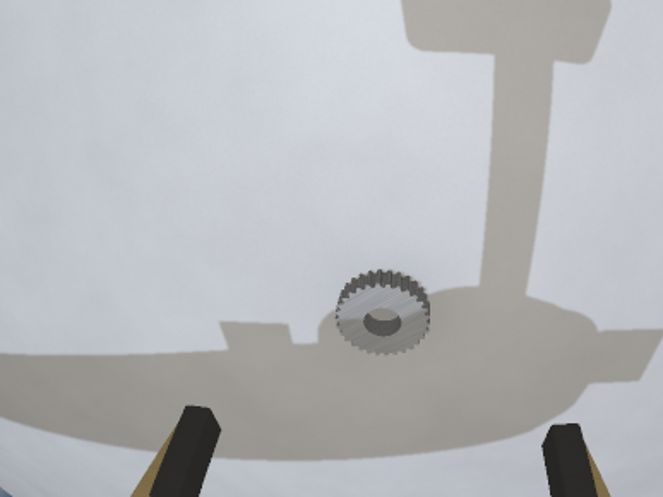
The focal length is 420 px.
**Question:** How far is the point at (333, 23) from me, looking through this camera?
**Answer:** Around 9.6 cm.

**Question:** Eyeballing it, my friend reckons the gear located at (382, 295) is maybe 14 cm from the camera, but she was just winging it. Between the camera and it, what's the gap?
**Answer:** Around 12.8 cm.

